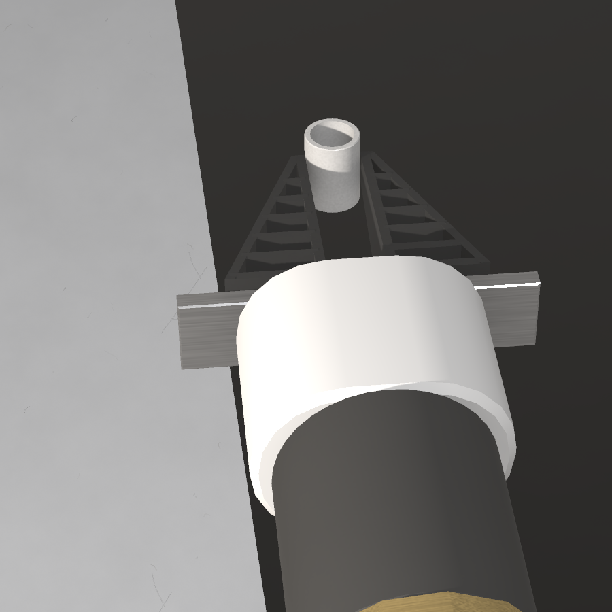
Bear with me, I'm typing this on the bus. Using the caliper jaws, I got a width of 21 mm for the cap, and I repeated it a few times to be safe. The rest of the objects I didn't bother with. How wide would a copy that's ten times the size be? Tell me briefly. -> It works out to 210 mm.
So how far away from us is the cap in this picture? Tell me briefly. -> That's 801 mm.
